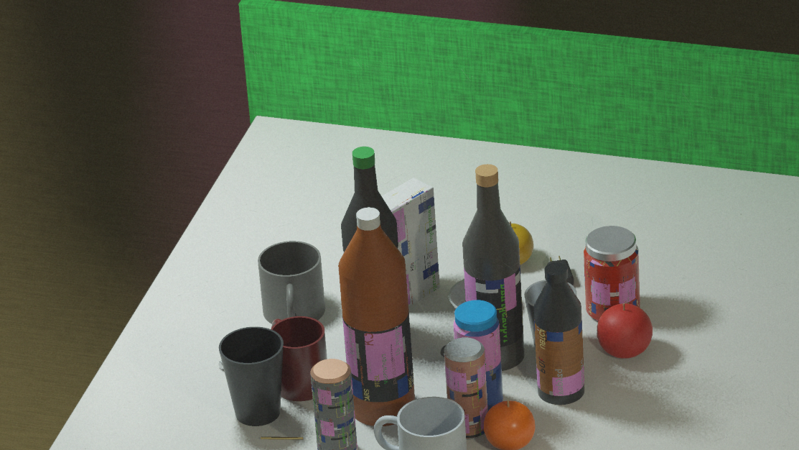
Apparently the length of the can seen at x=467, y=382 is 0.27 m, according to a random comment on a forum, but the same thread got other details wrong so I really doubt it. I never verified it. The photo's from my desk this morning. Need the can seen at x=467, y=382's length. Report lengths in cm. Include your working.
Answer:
Depth ≈ 476.6 cm
Opposite edges: (463, 338), (469, 438)
Size in the image = √((469 - 463)² + (438 - 338)²) = 100 px
Focal length ≈ 3620 px
Physical size = depth × size in the image / focal length = 476.6 × 100 / 3620 = 13.2 cm
